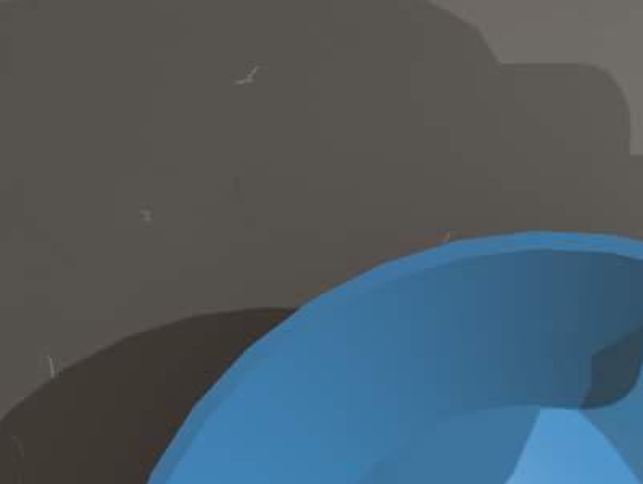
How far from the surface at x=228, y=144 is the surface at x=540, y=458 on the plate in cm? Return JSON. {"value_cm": 8.6}
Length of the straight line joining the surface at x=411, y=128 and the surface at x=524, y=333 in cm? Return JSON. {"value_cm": 4.5}
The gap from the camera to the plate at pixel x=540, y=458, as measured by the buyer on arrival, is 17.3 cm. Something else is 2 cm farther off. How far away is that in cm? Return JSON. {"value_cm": 19.3}
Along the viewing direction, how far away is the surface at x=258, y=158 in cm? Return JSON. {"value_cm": 17.8}
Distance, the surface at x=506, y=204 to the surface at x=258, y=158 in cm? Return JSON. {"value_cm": 4.9}
